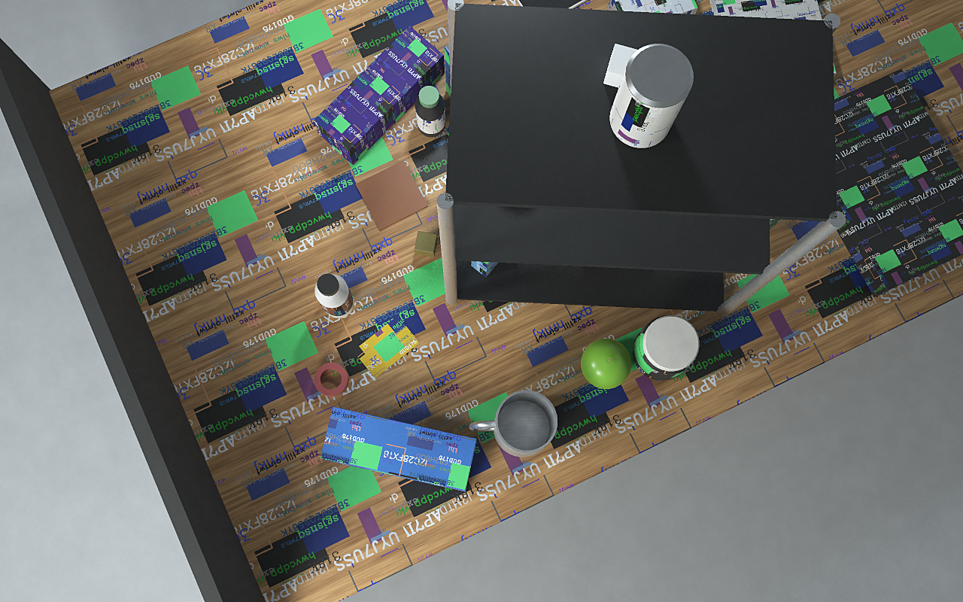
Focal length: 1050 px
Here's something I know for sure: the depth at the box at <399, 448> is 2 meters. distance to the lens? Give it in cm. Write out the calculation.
Distance = 200.0 cm (your figure)
There's nothing to calculate: the depth is 200.0 cm.
